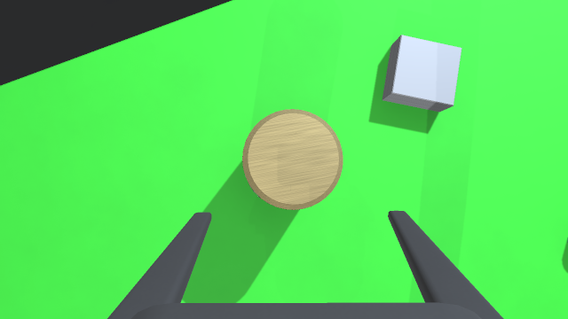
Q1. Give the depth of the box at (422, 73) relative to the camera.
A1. About 37.6 cm.

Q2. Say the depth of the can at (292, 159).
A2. About 27.7 cm.

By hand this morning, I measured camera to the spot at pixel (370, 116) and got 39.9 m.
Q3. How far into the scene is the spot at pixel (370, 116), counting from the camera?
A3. That 39.9 m doesn't fit this picture. I'd estimate 39.9 cm.

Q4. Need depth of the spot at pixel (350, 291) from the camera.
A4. About 38.1 cm.

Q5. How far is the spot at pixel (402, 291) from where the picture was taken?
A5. About 38.5 cm.

